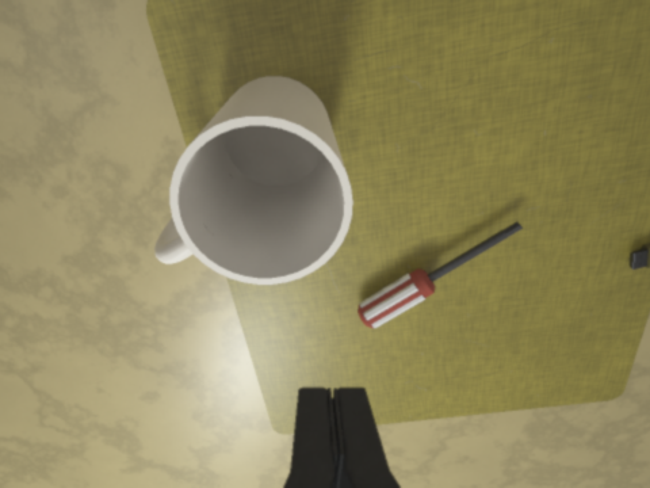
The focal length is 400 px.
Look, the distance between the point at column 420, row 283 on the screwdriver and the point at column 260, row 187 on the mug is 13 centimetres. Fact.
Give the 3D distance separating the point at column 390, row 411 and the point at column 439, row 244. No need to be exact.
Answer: 18 centimetres
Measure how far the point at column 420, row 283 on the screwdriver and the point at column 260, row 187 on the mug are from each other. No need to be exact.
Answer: 13 centimetres
